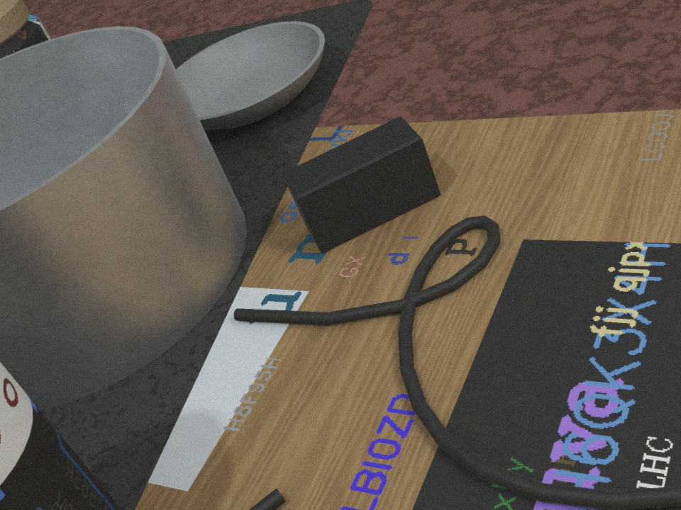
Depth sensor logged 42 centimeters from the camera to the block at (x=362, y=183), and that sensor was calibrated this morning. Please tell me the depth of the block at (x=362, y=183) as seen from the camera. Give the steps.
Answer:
Depth = 42.0 cm (from the question)
No estimate is needed, so the answer is 42.0 cm.
